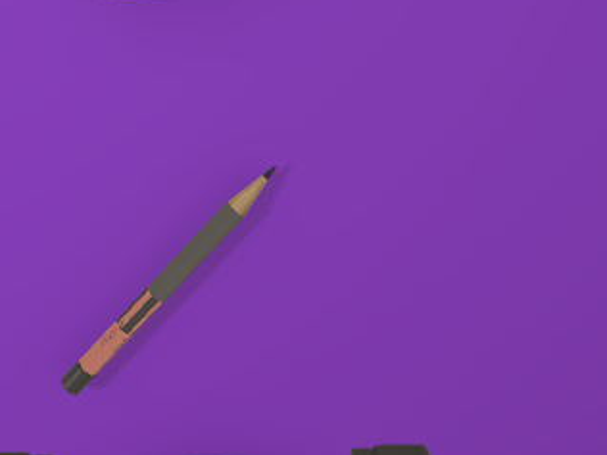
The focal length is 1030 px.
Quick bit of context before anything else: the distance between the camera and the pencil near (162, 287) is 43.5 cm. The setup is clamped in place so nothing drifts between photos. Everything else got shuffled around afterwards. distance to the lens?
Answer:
It's 43.5 cm away.
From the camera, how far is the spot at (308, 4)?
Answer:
Depth: 39.5 cm.
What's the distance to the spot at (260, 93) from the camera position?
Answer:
Depth: 41 cm.
